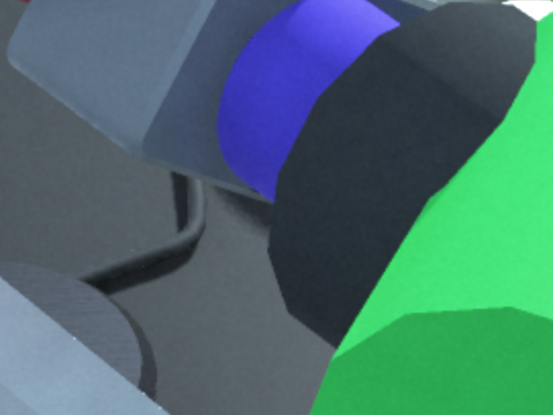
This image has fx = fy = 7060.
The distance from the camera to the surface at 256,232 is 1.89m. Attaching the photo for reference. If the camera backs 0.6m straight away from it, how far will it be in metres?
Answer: 2.49m.
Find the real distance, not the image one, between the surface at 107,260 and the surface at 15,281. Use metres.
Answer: 0.05m.
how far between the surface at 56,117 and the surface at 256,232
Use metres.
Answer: 0.07m.
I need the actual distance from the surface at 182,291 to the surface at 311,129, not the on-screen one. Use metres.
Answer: 0.53m.
